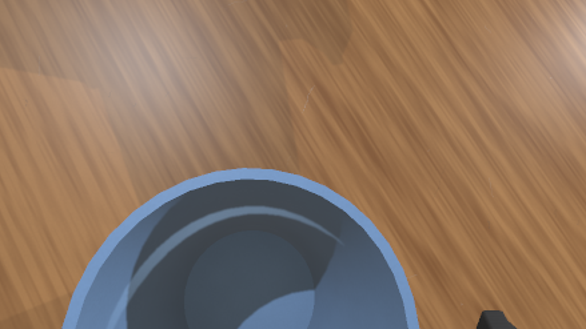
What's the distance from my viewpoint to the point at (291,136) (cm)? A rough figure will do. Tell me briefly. Maybe 20 centimeters.
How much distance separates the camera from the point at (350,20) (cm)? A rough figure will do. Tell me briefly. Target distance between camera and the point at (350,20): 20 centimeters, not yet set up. Depth: 21 centimeters.
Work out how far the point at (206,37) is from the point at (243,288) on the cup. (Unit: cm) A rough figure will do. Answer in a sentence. My estimate is 12 centimeters.
